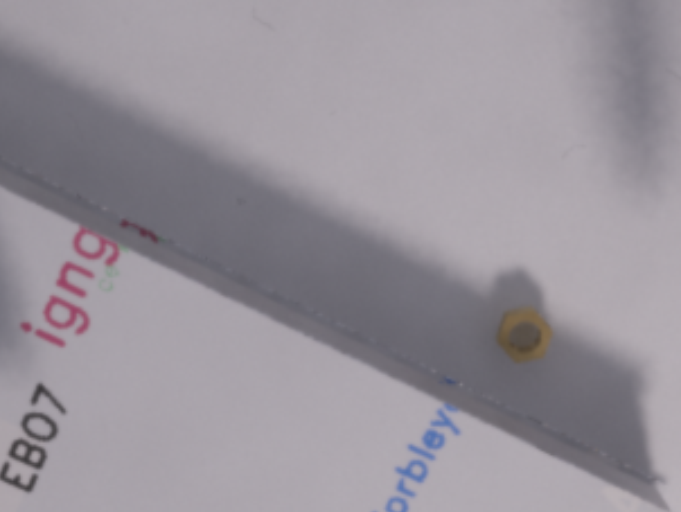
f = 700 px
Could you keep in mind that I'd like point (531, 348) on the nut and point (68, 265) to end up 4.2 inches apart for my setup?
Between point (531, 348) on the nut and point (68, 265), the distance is 3.3 inches.
